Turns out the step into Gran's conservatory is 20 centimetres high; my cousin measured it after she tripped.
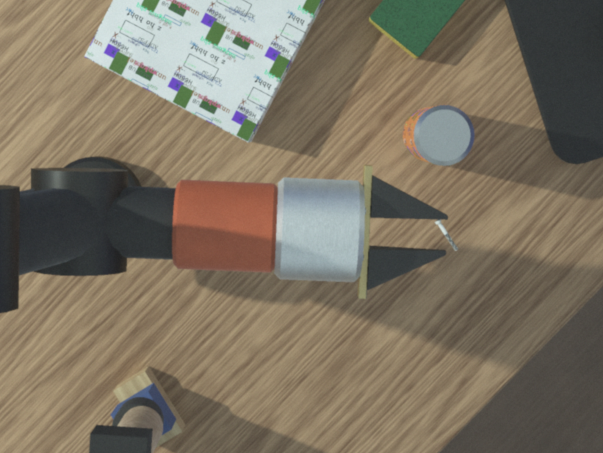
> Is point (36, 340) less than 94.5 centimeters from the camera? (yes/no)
No.
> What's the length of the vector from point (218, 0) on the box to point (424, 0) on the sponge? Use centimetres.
Roughly 19.4 centimeters in a straight line.
